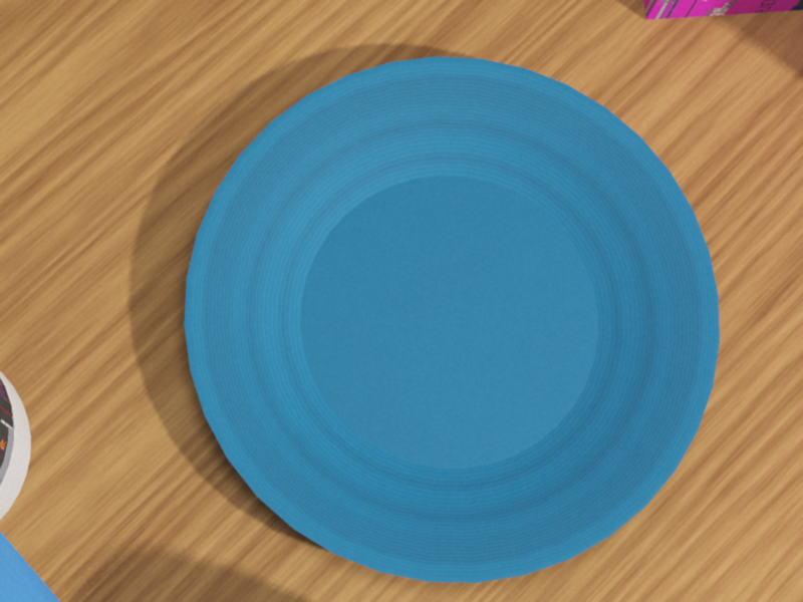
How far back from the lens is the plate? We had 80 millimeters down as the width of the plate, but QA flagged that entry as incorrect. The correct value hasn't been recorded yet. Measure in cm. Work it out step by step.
Real size ≈ 21.9 cm
Opposite edges: (185, 319), (719, 319)
Size in pixels = 719 - 185 = 534 px
Focal length ≈ 1560 px
Distance from the camera = focal length * real size / size in pixels = 1560 * 21.9 / 534 = 64.0 cm
